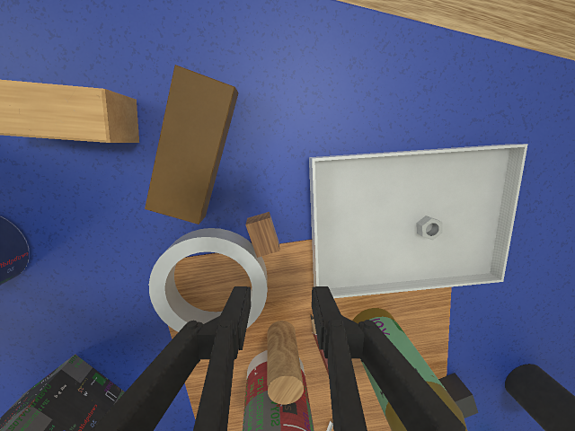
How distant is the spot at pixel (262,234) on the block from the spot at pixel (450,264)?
About 8in
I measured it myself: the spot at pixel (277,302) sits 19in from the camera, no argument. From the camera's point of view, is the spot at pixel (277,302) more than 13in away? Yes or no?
Yes
